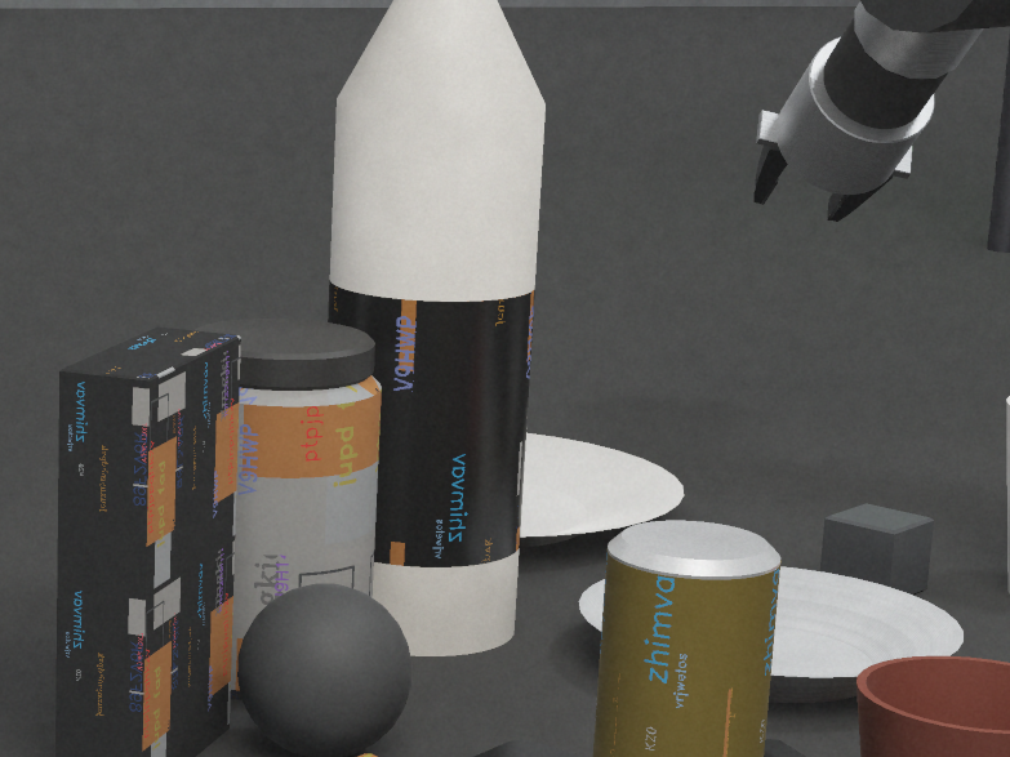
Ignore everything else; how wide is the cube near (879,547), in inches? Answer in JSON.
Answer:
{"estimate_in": 1.4}
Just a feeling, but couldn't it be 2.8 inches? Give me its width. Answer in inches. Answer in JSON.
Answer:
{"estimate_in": 1.4}
